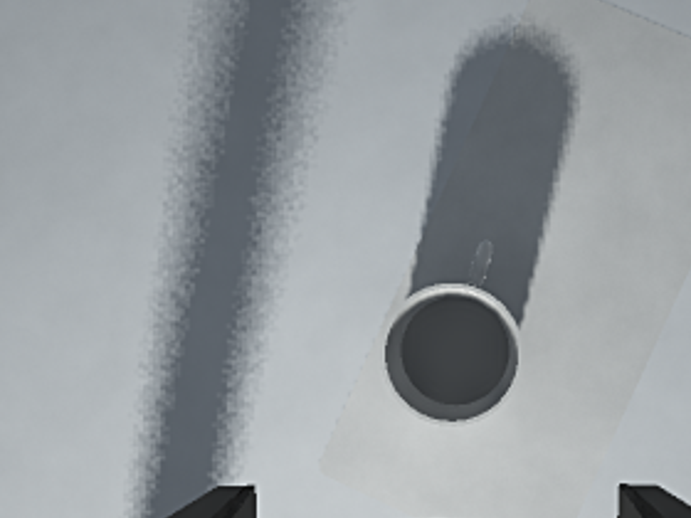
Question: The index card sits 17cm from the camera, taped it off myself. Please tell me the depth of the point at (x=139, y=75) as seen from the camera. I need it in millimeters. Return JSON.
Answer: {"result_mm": 598}

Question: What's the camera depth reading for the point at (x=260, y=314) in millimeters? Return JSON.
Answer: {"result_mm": 557}

